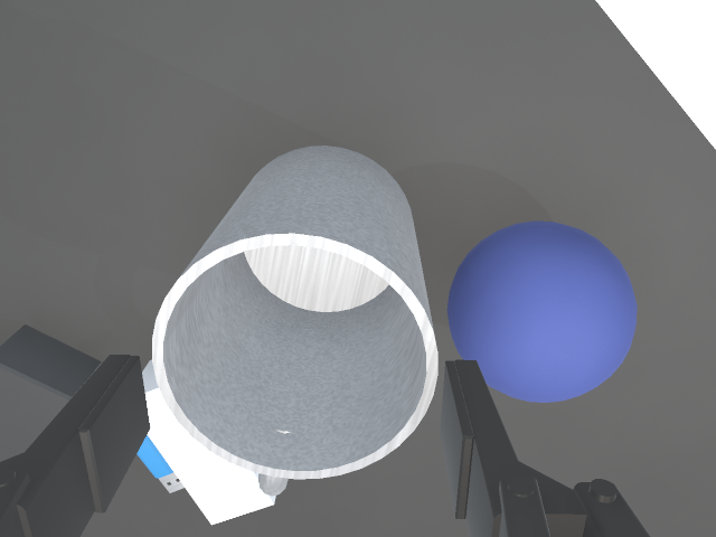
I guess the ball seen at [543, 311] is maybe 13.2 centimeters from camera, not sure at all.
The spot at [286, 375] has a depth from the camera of 21.2 centimeters.
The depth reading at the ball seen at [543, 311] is 19.1 centimeters.
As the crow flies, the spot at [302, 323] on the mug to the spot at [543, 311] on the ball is 10.1 centimeters.
